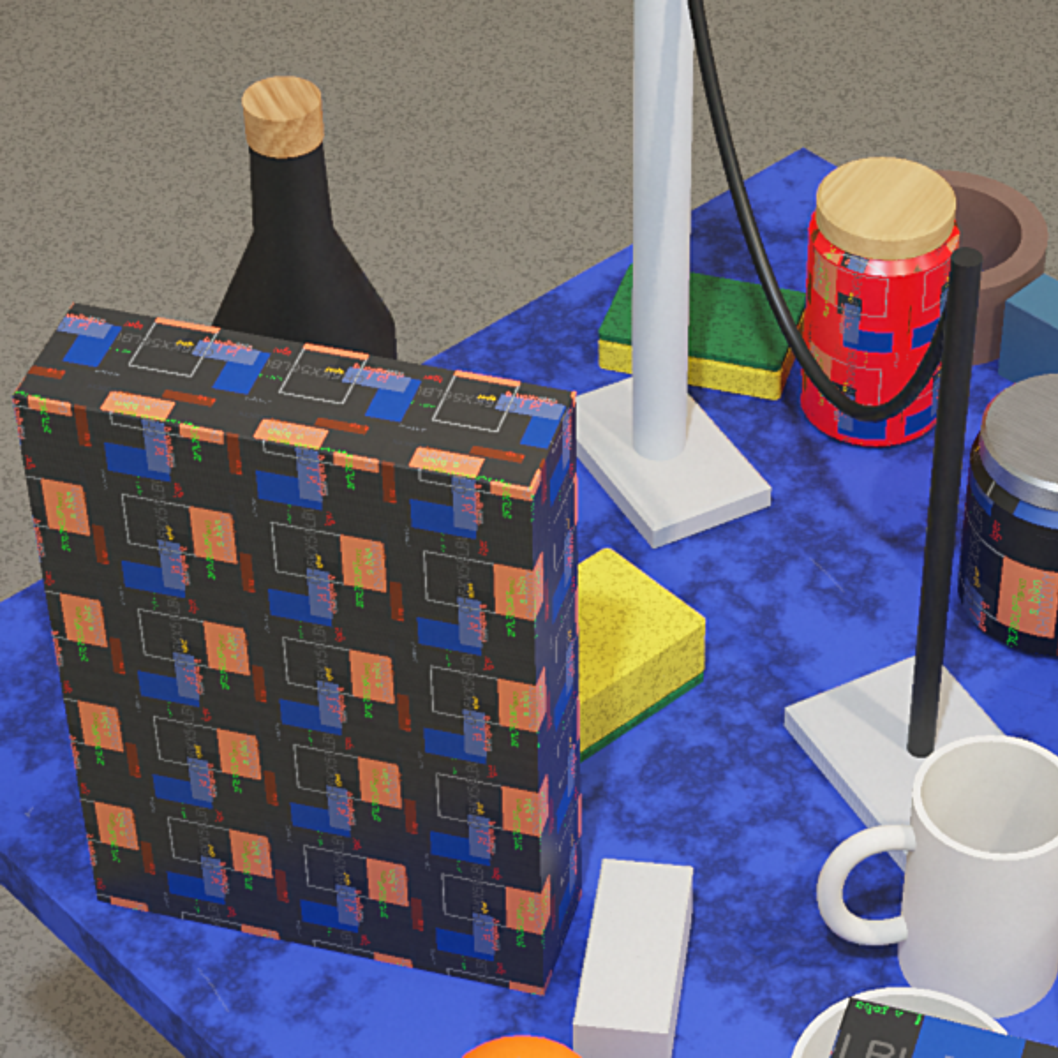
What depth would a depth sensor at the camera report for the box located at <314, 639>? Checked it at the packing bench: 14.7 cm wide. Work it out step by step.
True size ≈ 14.7 cm (given)
Edge pixels: (46, 602), (579, 697)
Size in pixels = √((579 − 46)² + (697 − 602)²) = 541 px
Focal length ≈ 3100 px
Distance = focal length × true size / size in pixels = 3100 × 14.7 / 541 = 84.2 cm
